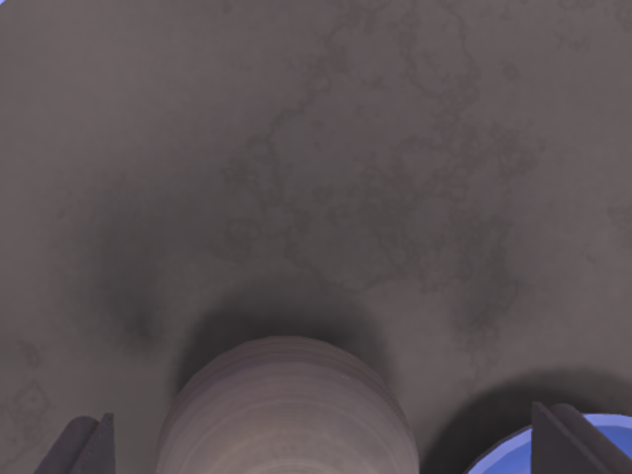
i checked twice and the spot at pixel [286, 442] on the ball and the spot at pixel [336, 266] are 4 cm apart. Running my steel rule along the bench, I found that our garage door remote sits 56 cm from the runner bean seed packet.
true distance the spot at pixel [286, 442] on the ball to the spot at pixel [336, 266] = 4 cm
